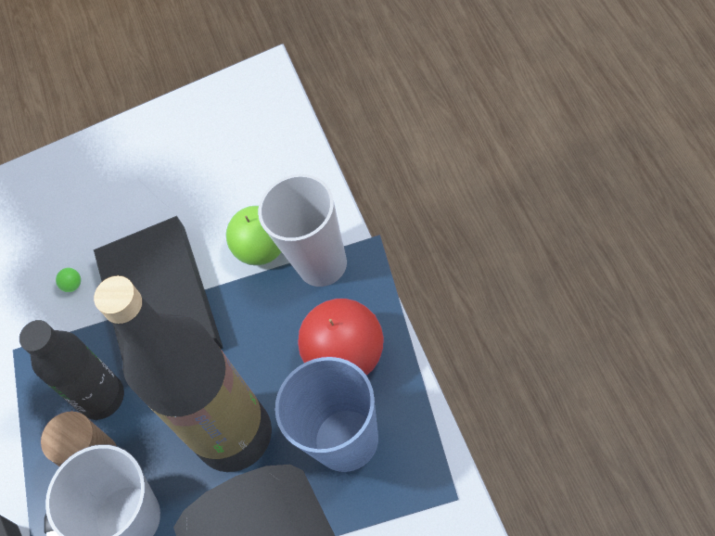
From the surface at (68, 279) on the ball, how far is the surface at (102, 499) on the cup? Approximately 23.9 cm
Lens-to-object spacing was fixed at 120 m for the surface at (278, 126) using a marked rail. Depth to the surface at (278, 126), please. It looks closer to 122.9 cm, so I'd double-check that 120 m.
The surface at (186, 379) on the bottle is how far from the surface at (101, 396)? Approximately 22 cm
